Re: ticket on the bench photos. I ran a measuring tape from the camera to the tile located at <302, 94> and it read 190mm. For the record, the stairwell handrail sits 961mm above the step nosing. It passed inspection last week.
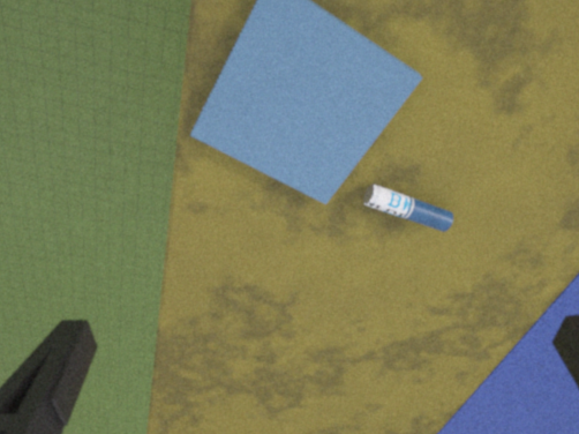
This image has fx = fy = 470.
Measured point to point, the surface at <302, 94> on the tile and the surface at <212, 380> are 204mm apart.
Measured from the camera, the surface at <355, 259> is 247mm away.
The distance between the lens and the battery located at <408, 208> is 217mm.
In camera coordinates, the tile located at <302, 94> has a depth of 190mm.
